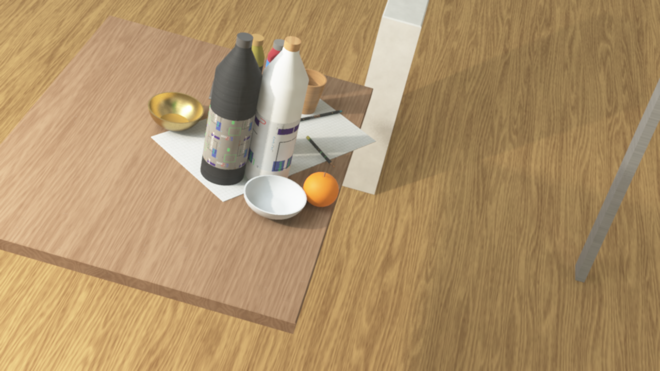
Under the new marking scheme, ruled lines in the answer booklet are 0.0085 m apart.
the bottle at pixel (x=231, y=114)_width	0.09 m.
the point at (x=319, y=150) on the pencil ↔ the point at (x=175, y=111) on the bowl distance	0.32 m.
